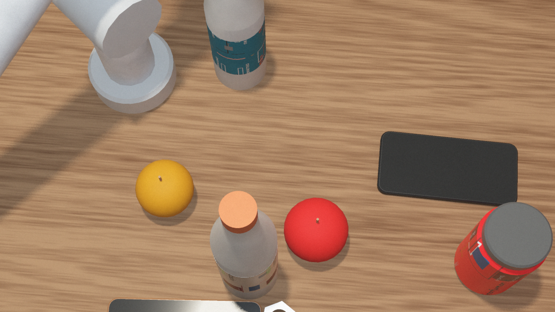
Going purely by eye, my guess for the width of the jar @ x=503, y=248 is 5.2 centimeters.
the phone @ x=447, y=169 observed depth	85.9 centimeters
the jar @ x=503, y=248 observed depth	70.6 centimeters
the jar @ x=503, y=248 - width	6.5 centimeters
